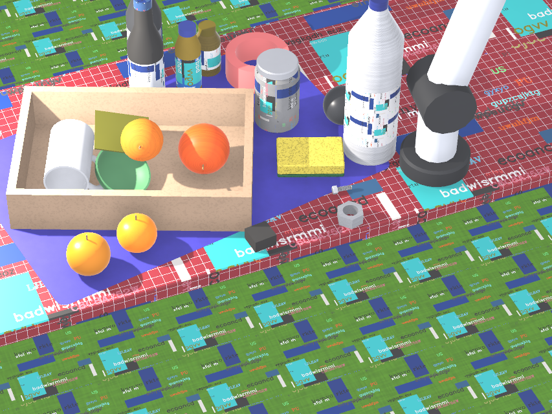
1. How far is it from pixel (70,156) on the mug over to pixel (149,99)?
0.21 metres.
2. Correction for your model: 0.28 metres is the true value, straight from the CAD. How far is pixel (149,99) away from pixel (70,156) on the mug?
0.28 metres.
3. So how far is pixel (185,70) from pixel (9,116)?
0.41 metres.
